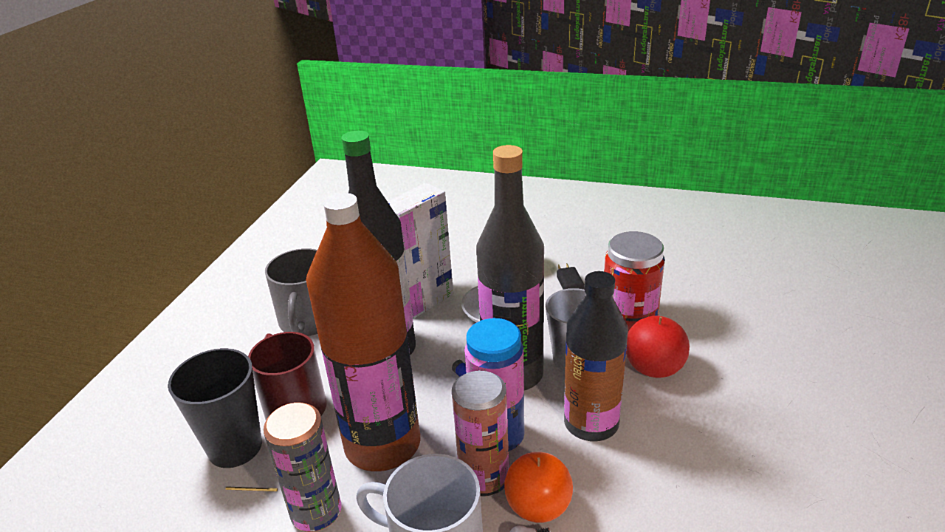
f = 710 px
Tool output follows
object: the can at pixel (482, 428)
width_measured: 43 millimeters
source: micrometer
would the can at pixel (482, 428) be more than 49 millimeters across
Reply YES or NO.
NO.
